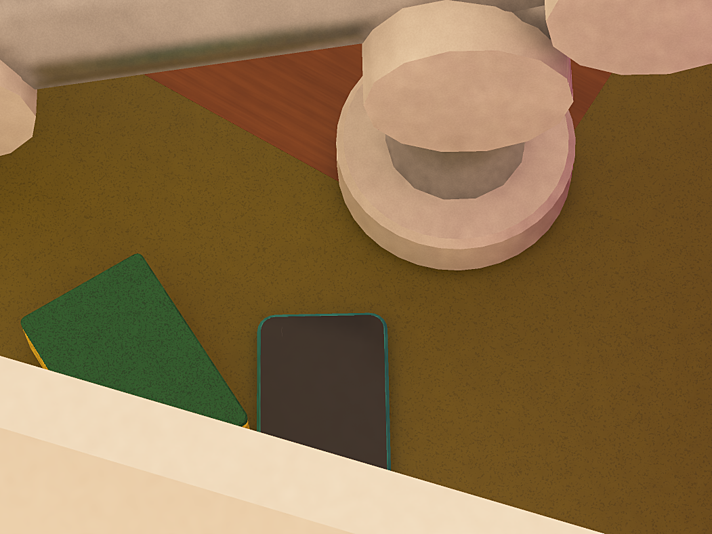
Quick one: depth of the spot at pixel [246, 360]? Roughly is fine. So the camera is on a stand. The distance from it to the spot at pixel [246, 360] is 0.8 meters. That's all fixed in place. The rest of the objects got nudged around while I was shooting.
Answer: 0.8 meters
